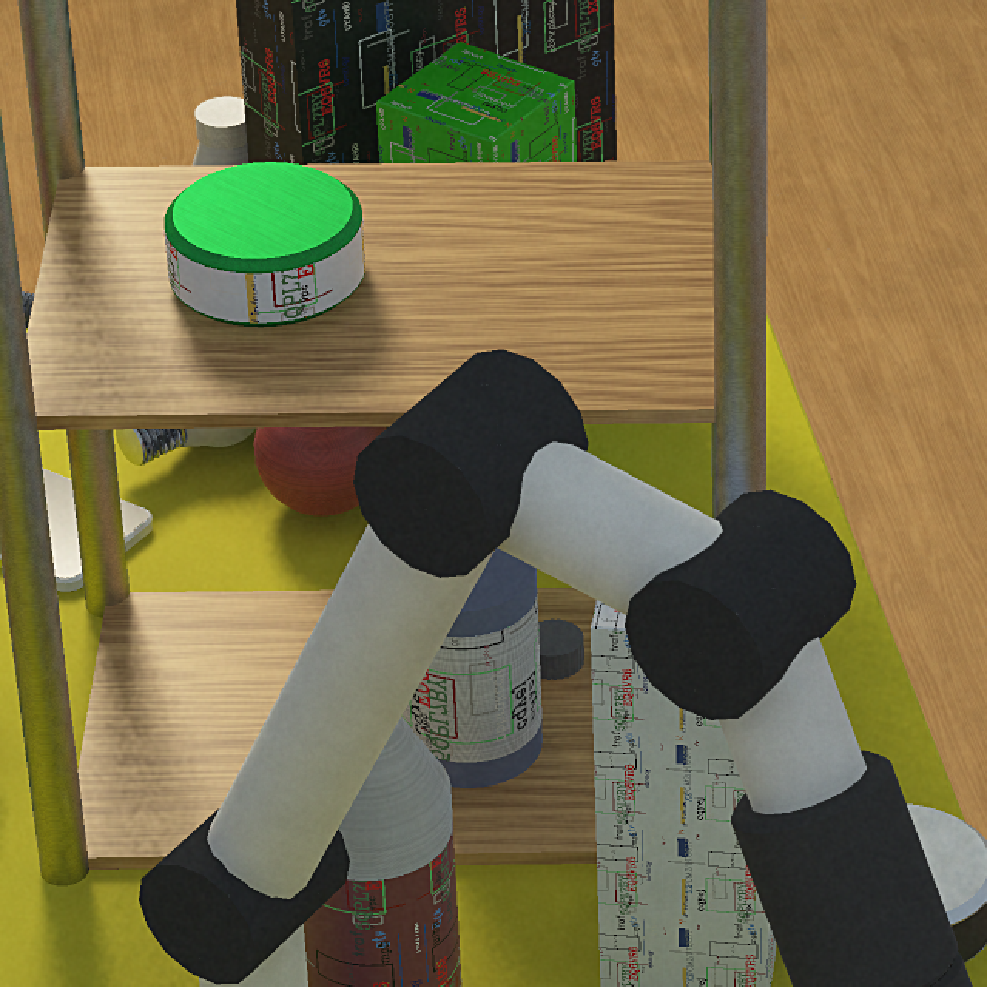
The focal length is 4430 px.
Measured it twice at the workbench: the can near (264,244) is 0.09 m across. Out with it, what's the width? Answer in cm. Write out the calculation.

True size ≈ 9.0 cm, as given
So the width is 9.0 cm.
